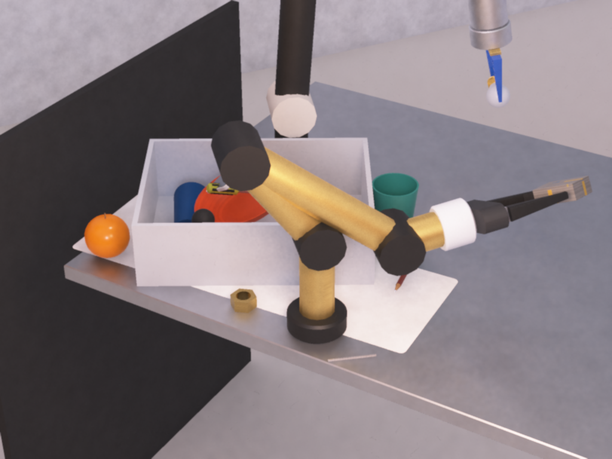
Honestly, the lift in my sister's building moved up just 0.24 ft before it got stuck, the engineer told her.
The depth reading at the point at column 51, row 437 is 9 ft.
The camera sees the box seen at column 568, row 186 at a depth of 6 ft.
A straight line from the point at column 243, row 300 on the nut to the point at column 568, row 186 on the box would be 2 ft long.
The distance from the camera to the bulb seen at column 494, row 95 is 8 ft.
